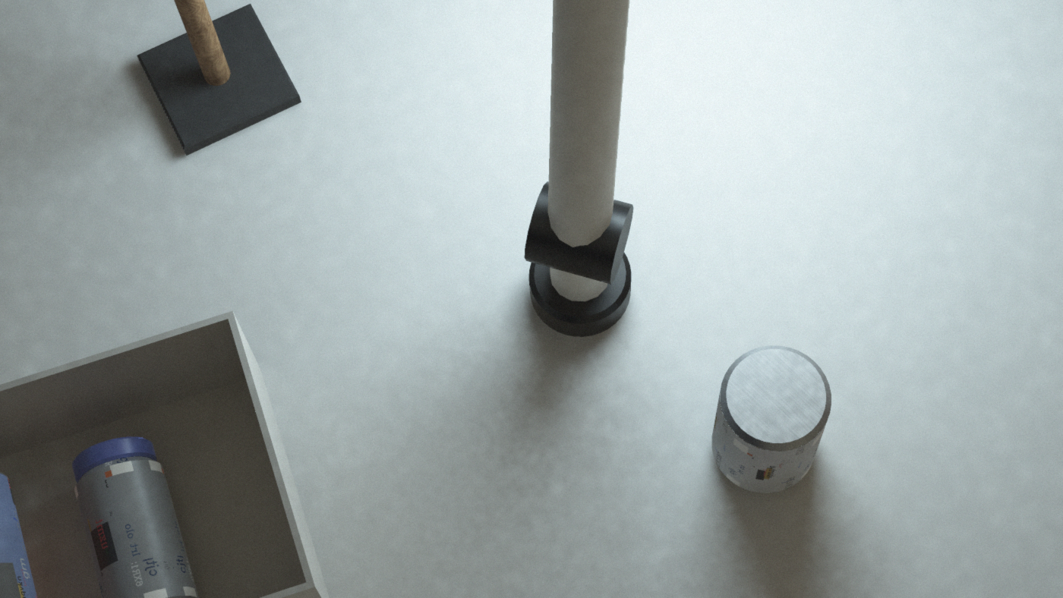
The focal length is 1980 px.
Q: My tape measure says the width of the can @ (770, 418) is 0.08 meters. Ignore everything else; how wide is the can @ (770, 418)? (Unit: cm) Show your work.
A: Actual span ≈ 8.0 cm (as stated)
No estimate is needed, so the answer is 8.0 cm.
